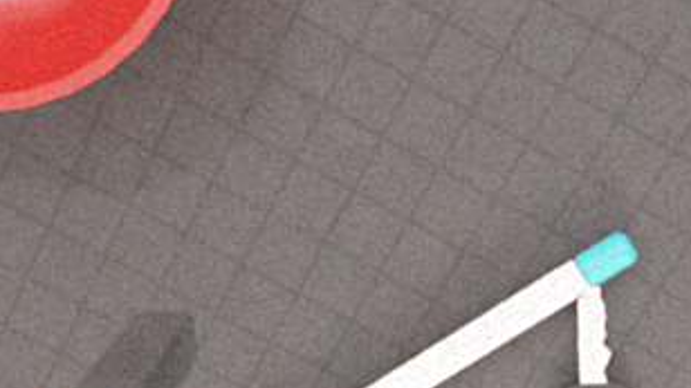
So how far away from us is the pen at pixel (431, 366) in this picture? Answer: 25 cm or so.
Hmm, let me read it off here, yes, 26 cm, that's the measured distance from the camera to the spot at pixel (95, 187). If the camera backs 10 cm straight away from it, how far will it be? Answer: Going by the figure you gave, it's 36 cm.
